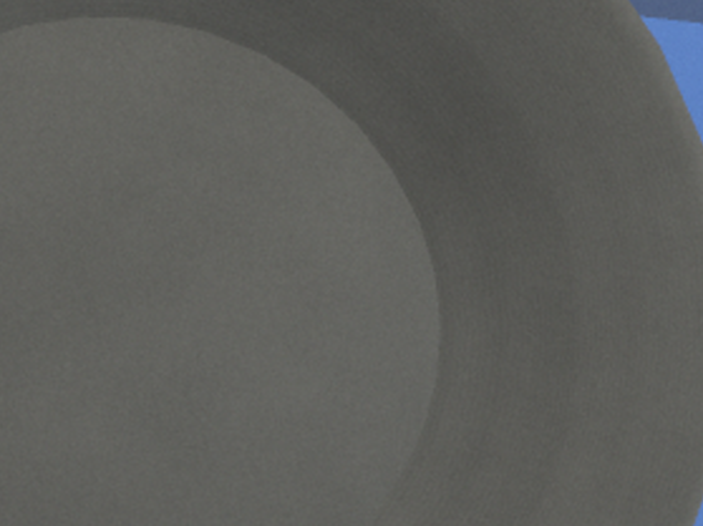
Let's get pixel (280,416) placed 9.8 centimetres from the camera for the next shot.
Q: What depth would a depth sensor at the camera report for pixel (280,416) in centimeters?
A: 21.6 centimetres
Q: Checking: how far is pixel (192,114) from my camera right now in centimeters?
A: 20 centimetres
